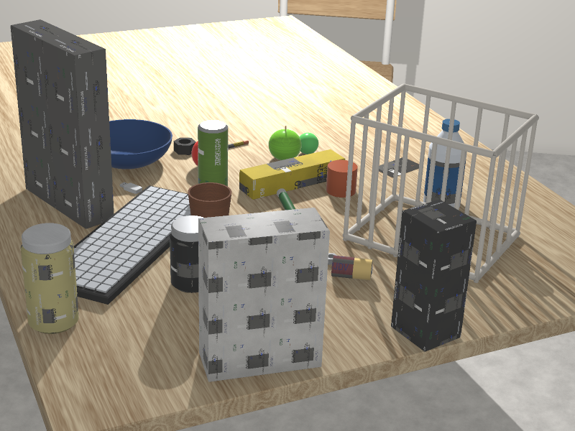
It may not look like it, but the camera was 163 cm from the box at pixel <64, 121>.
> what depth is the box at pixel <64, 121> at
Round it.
163 cm
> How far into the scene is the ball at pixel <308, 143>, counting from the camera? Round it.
196 cm
